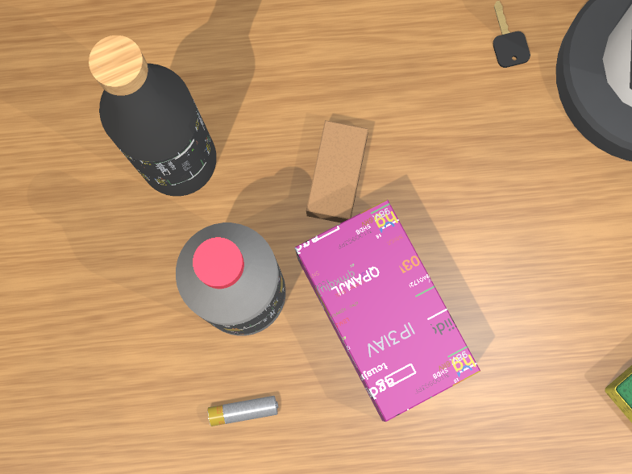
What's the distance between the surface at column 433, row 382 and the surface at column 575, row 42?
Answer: 28.1 centimeters
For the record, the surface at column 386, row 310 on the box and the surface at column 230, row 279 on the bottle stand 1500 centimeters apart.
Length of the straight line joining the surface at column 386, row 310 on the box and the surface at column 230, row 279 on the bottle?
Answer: I think there's been a mix-up: it looks like 13.9 centimeters, not 1500 centimeters.
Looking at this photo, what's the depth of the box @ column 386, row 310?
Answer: 73.5 centimeters
